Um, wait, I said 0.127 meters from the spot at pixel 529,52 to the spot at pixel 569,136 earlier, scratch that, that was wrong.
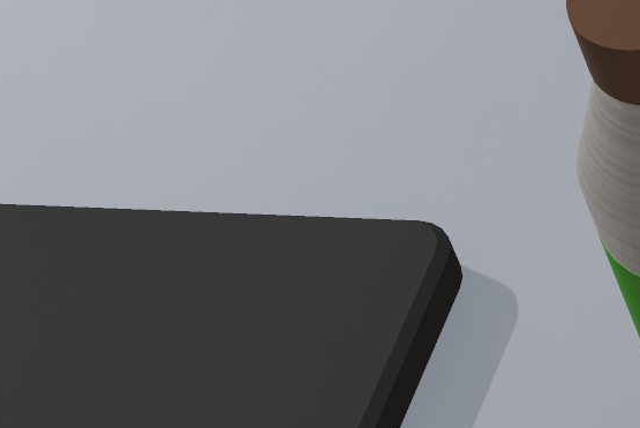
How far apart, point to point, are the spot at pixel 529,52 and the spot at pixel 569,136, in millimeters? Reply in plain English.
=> Roughly 27 mm in a straight line.
